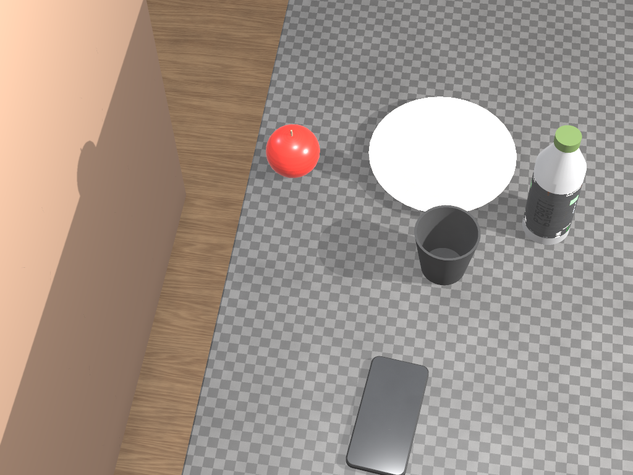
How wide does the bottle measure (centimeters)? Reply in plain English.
Maybe 6 cm.
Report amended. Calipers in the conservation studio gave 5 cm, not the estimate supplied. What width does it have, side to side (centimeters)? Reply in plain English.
5 cm, as you mentioned.
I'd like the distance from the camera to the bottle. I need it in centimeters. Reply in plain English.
The depth is 117 cm.
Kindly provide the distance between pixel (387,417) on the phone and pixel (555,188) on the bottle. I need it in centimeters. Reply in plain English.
Straight line: 29 cm.
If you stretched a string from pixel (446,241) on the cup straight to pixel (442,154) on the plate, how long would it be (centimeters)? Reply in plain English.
13 cm
